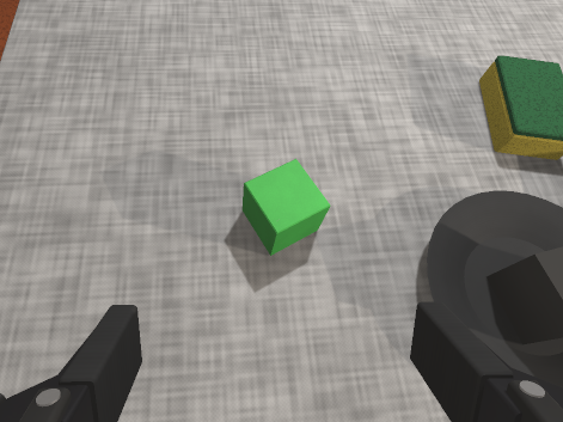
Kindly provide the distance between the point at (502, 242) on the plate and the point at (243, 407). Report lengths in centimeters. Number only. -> 22.5
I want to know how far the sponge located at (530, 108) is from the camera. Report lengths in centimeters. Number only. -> 32.3
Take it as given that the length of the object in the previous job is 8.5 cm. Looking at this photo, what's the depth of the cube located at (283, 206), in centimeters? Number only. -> 24
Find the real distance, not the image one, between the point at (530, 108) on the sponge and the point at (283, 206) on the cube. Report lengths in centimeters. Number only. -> 23.7
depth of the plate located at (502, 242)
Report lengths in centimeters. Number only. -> 29.3
